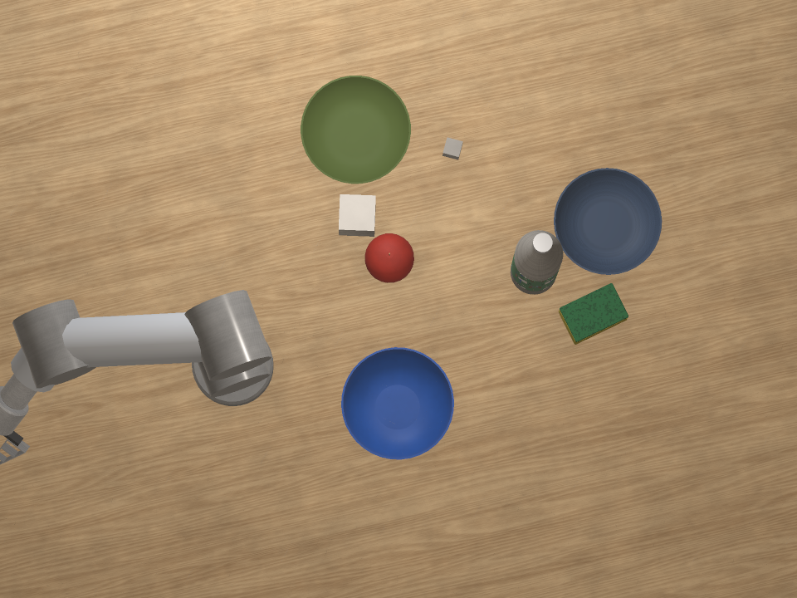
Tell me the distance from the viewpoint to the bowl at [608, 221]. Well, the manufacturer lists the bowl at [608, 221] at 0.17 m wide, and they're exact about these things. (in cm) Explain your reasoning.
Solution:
Actual size ~ 17.0 cm (your figure)
Edges: (554, 221), (661, 221)
Apparent size = 661 - 554 = 107 px
Focal length ~ 3230 px
Distance = focal length * actual size / apparent size = 3230 * 17.0 / 107 = 513.2 cm
